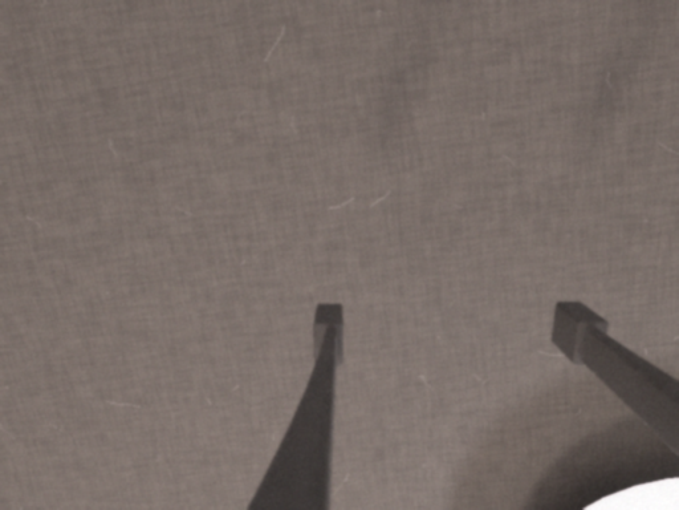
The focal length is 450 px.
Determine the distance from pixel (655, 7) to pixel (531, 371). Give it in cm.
around 14.7 cm
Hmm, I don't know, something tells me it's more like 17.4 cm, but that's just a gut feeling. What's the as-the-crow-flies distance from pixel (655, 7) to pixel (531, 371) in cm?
around 14.7 cm
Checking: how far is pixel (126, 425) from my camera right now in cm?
around 20.2 cm
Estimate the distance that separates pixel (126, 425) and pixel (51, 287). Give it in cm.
around 6.9 cm
